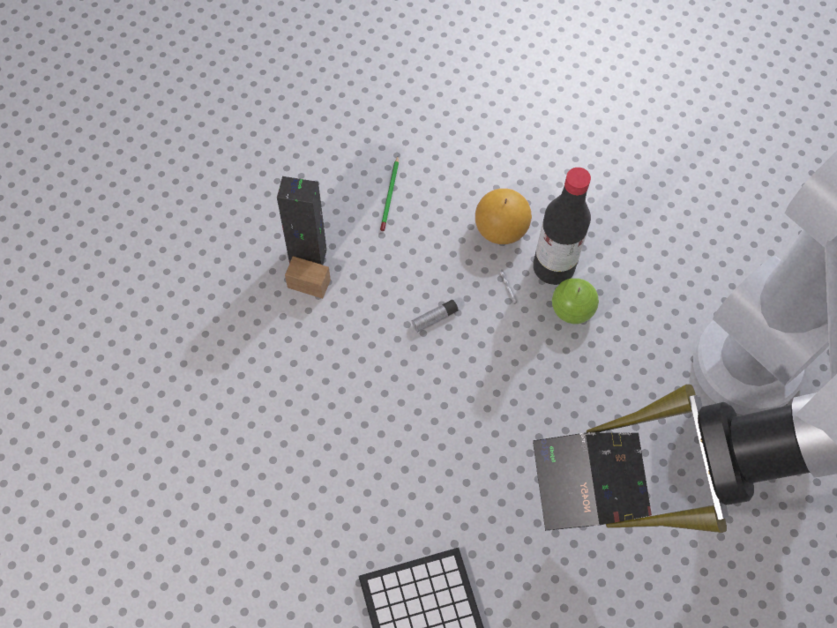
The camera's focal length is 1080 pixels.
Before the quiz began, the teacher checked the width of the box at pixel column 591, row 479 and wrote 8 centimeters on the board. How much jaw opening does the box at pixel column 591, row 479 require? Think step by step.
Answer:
Real span ~ 8.0 cm (from the question)
There's nothing to calculate: the width is 8.0 cm.
